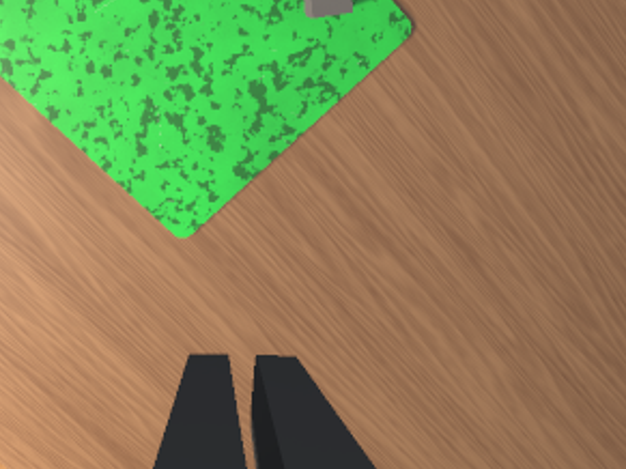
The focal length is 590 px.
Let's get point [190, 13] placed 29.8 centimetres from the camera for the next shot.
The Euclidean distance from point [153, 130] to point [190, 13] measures 8.8 centimetres.
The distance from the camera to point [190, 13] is 38.8 centimetres.
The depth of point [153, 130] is 41.6 centimetres.
